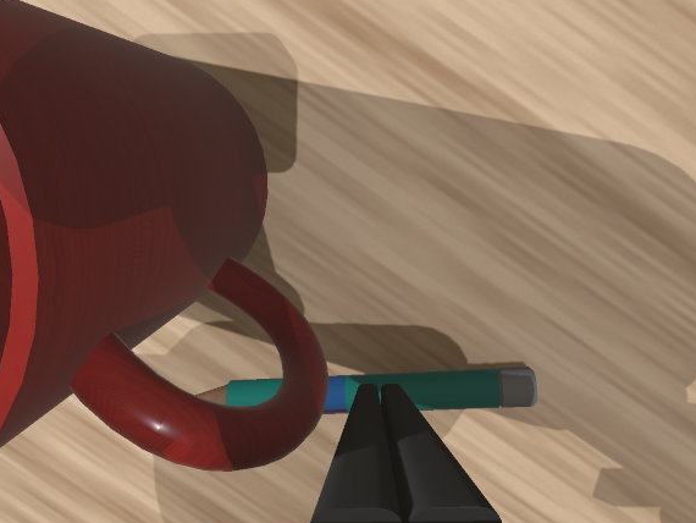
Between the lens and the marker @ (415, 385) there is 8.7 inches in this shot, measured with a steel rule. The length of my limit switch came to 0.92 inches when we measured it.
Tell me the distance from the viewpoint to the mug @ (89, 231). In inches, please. 3.9 inches
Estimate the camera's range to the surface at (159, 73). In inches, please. 6.1 inches
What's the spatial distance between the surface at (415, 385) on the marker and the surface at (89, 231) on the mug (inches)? 5.8 inches
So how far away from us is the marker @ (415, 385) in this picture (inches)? 8.7 inches
